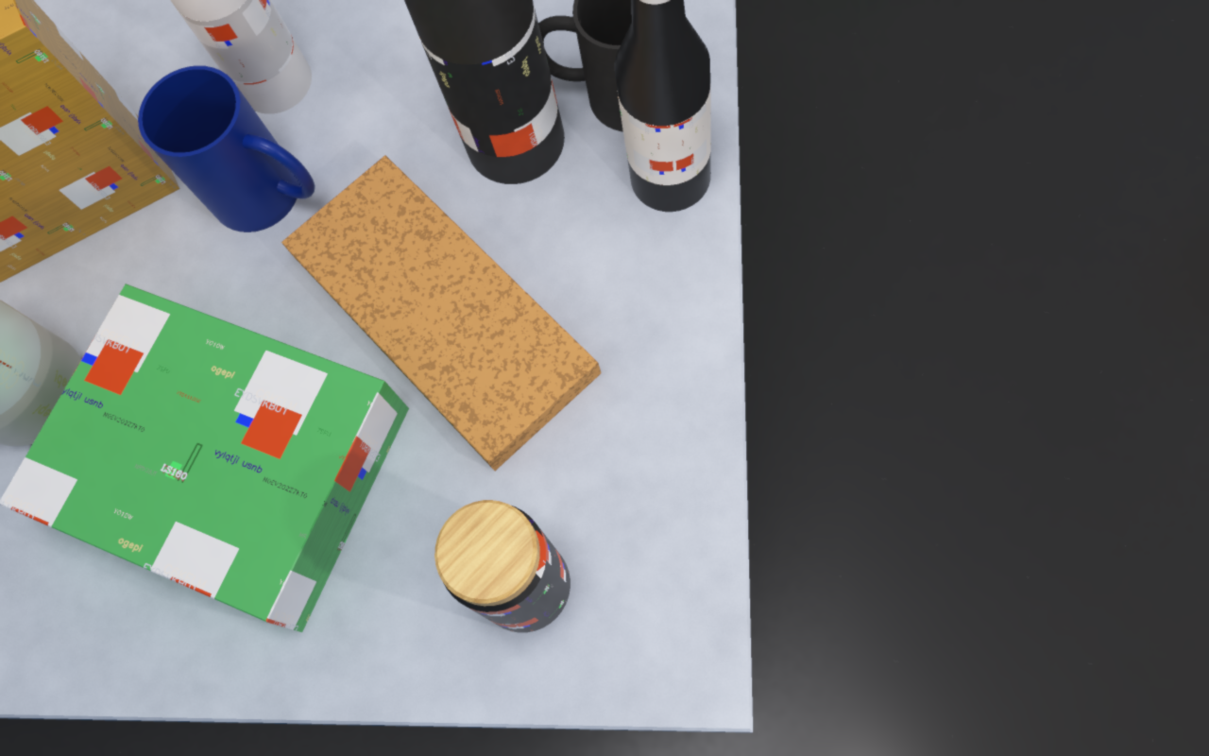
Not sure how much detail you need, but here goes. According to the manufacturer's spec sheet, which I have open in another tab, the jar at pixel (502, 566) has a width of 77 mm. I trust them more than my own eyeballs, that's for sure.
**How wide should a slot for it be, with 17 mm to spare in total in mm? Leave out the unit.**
94

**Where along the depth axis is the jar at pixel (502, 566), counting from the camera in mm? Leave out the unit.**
785

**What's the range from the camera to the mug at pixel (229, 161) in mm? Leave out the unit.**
997

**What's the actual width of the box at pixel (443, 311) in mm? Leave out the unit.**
137

